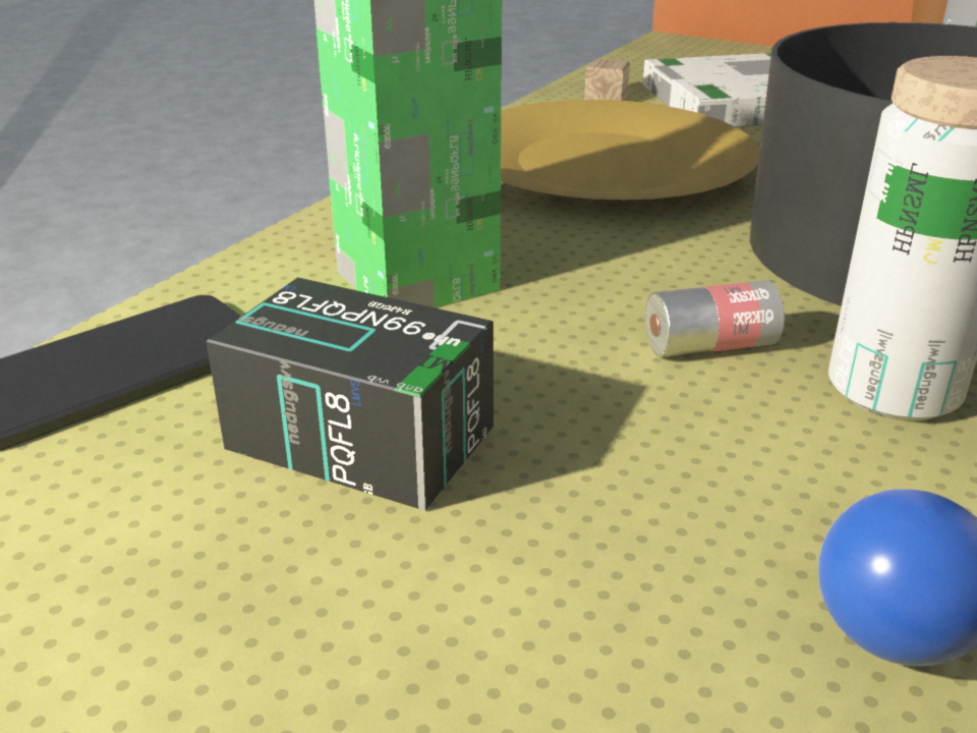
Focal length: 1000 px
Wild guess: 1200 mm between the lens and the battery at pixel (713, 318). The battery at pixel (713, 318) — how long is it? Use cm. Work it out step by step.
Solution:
Distance from the camera ~ 49.6 cm
Opposite edges: (645, 326), (783, 311)
Size in pixels = sqrt((783 - 645)**2 + (326 - 311)**2) = 139 px
Physical size = distance from the camera * size in pixels / focal length = 49.6 * 139 / 1000 = 6.9 cm
